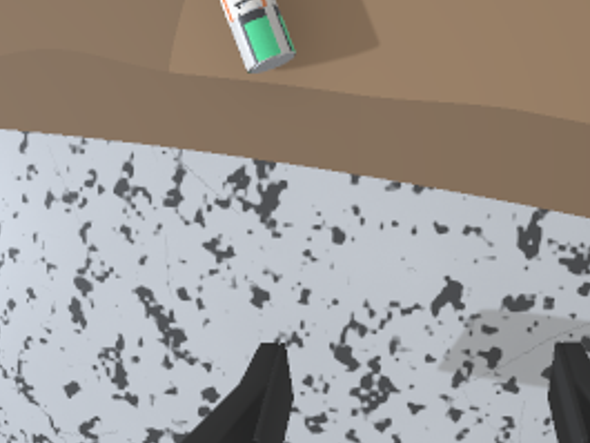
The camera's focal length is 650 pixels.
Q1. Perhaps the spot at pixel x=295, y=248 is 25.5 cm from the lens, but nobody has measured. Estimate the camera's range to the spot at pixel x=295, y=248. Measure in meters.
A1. 0.191 meters

